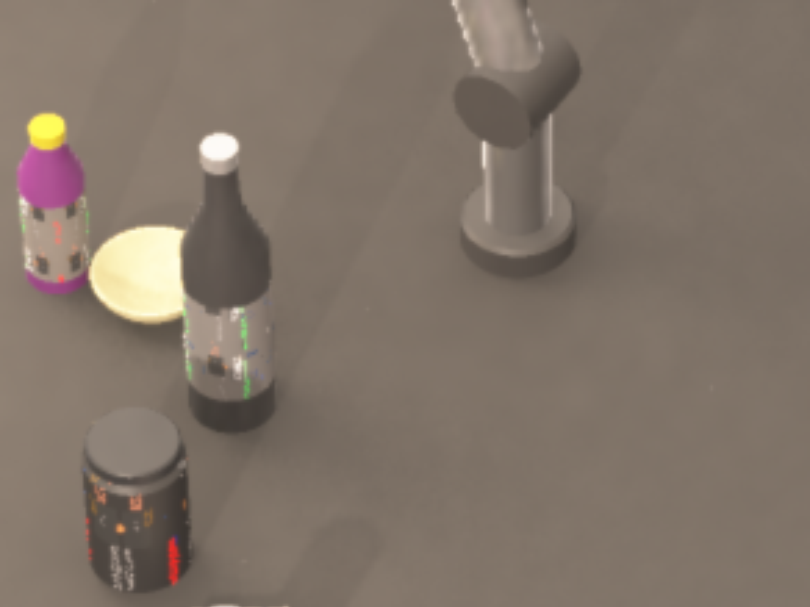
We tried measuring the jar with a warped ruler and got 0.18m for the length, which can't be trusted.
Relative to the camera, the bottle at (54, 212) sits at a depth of 5.49m.
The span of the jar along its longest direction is 0.16m.
